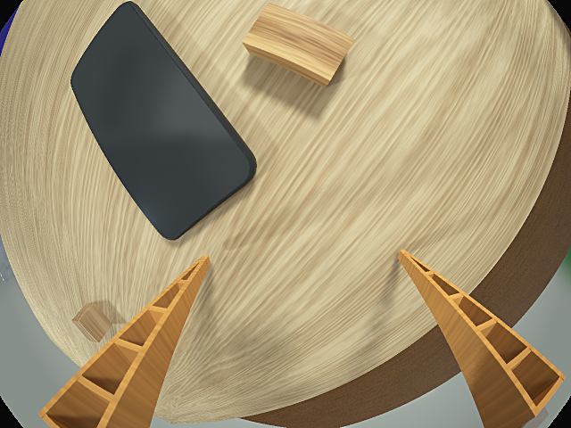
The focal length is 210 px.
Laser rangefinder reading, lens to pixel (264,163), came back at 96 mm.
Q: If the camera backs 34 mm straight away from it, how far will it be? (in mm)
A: 130 mm
